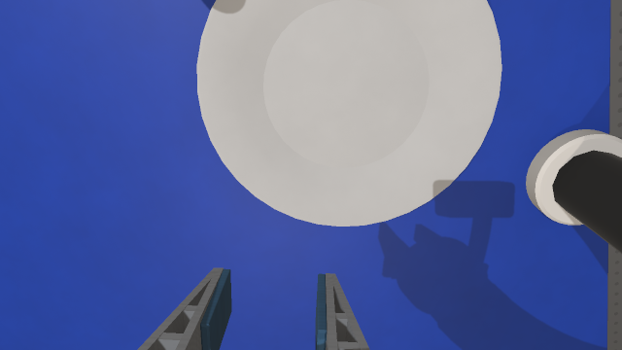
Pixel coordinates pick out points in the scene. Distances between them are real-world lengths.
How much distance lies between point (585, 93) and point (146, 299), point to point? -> 49.3 centimetres
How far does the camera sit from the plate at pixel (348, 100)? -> 33.6 centimetres
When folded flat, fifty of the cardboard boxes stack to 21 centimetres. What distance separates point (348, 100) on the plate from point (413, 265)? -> 19.2 centimetres
